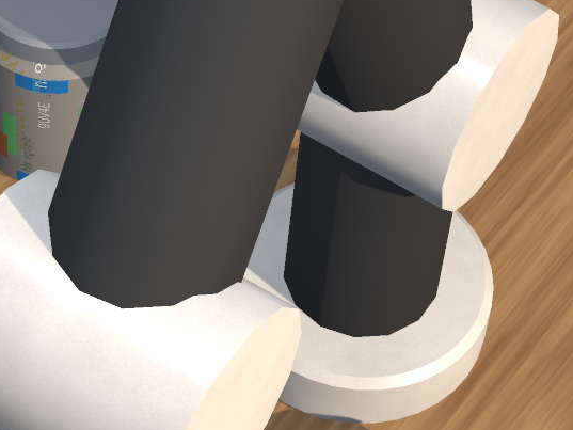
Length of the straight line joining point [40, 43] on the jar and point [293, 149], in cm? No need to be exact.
16cm

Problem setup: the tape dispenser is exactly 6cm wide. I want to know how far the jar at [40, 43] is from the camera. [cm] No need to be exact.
122cm

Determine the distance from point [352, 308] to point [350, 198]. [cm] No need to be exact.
8cm

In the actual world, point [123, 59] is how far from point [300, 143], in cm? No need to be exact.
28cm

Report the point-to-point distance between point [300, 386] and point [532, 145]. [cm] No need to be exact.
19cm

